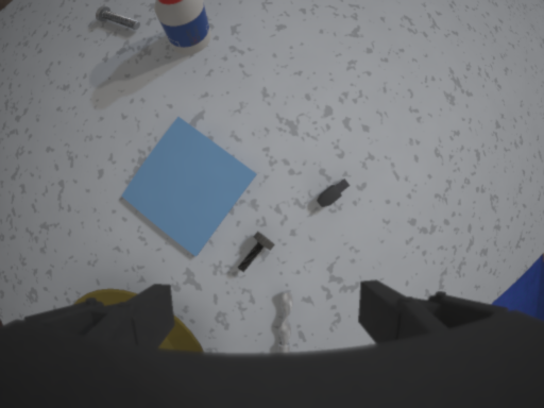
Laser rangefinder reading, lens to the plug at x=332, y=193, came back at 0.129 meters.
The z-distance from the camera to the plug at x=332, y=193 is 0.129 meters.
